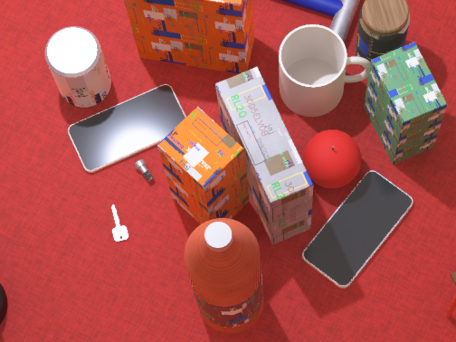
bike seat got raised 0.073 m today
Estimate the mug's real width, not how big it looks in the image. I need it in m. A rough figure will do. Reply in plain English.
Approximately 0.1 m.
